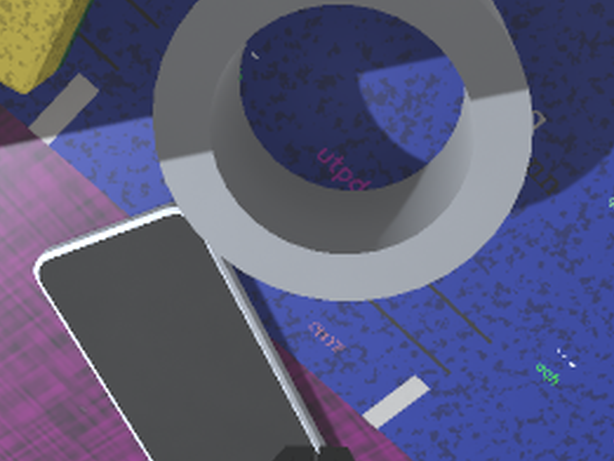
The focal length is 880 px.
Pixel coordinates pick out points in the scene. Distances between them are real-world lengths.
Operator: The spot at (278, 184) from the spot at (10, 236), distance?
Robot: Just about 10.8 centimetres.
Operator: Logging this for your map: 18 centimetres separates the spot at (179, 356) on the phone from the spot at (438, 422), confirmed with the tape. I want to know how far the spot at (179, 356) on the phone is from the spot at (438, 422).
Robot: According to the information above, 18 centimetres.
